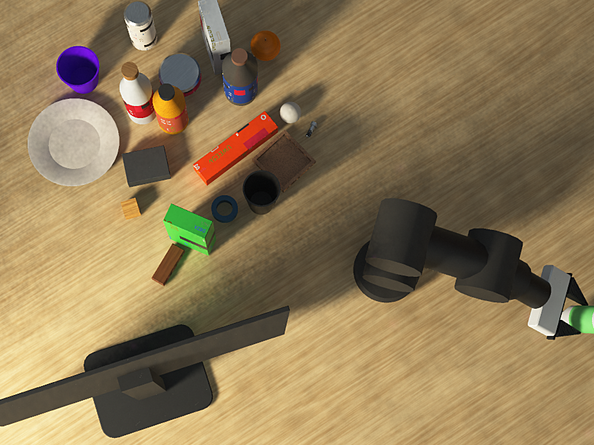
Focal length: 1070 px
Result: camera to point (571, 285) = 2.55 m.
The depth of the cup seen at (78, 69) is 2.78 m.
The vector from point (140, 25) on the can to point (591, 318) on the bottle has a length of 1.3 m.
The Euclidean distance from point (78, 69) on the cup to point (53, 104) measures 0.12 m.
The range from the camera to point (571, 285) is 2.55 m.
